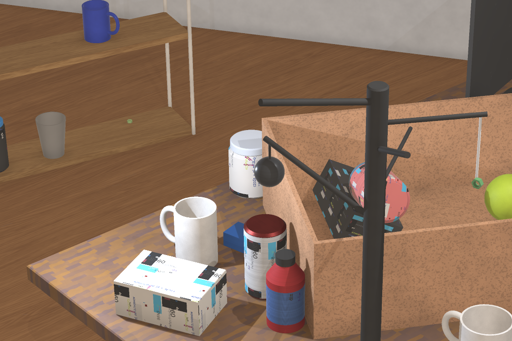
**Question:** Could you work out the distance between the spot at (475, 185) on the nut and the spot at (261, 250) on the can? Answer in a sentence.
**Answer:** The segment joining the spot at (475, 185) on the nut and the spot at (261, 250) on the can has a length of 0.47 m.

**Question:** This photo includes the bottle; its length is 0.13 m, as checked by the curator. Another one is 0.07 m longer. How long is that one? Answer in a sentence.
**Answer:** Going by the figure you gave, it's 0.2 m.

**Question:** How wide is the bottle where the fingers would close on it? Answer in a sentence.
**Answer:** The width of the bottle is 0.06 m.

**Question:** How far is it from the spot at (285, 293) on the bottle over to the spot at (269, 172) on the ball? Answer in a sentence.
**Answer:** A straight line from the spot at (285, 293) on the bottle to the spot at (269, 172) on the ball would be 0.27 m long.

